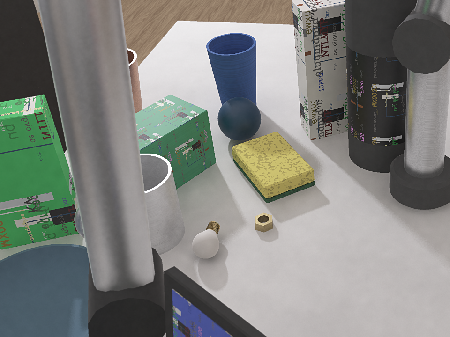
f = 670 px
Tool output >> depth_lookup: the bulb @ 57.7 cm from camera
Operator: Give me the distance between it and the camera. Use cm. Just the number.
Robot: 57.7
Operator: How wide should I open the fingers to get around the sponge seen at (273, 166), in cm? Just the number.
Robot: 5.8
